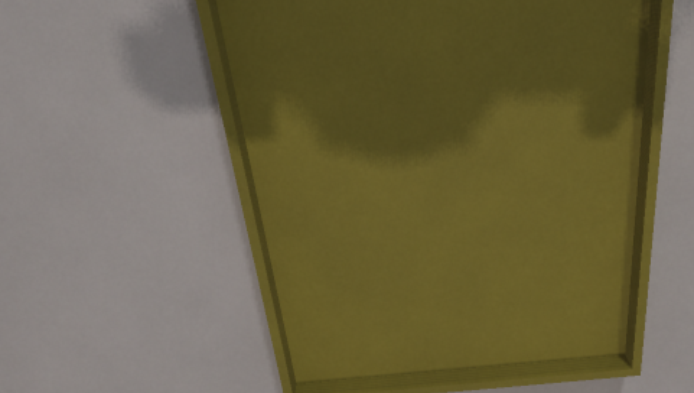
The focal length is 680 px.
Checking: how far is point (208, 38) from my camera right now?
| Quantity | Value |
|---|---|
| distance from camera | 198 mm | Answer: The depth is 198 mm.
